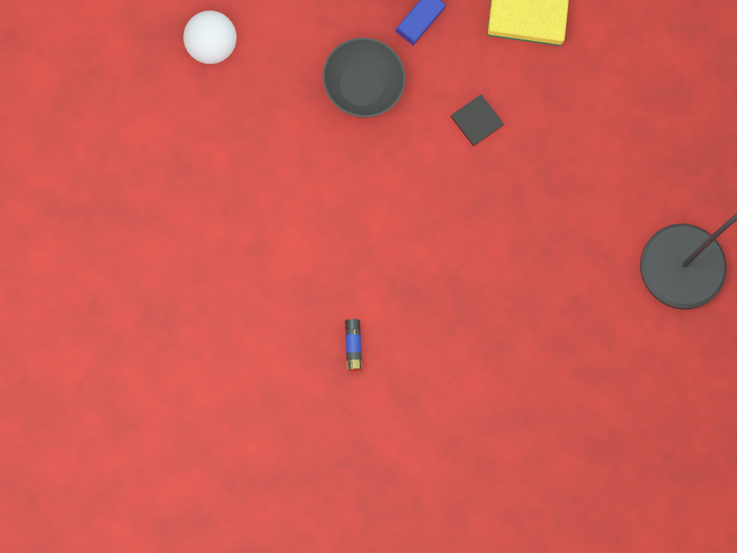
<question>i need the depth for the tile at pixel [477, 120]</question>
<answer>3.3 meters</answer>
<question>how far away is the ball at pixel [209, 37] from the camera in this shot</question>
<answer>3.22 meters</answer>
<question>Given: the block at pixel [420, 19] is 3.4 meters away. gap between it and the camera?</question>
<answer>3.4 meters</answer>
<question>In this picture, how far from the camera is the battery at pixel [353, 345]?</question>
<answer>3.28 meters</answer>
